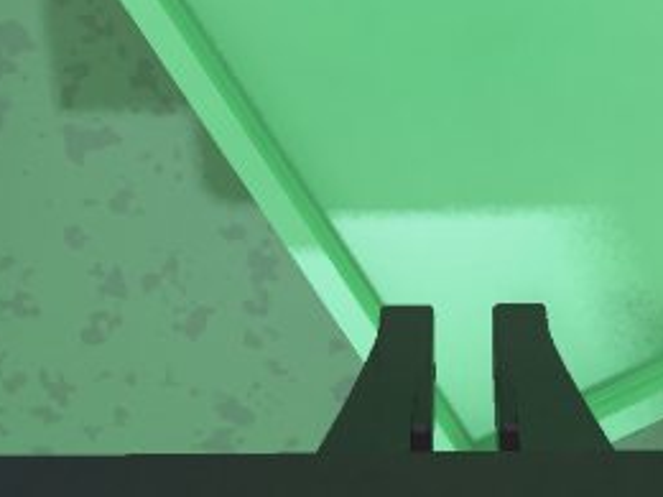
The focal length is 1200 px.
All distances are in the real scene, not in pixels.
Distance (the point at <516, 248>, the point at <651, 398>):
1.2 in.
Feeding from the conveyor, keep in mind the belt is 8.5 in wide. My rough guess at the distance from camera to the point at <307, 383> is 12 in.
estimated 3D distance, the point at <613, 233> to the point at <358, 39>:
1.9 in.
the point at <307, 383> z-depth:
7.7 in.
